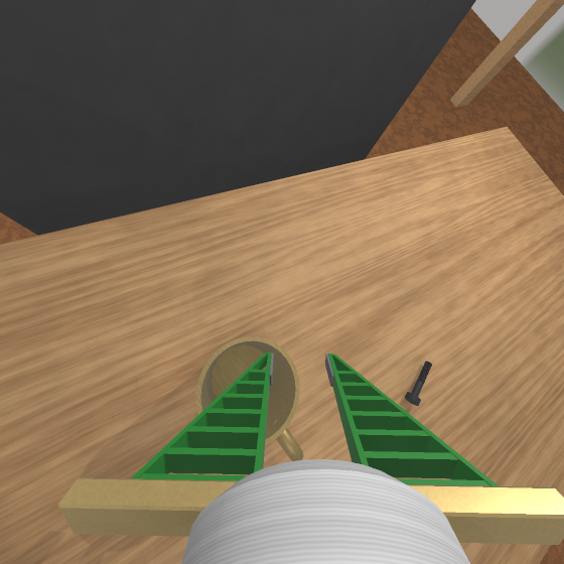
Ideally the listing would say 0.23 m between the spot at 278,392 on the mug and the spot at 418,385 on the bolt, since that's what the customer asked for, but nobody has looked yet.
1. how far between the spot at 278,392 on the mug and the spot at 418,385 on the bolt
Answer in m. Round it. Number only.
0.18
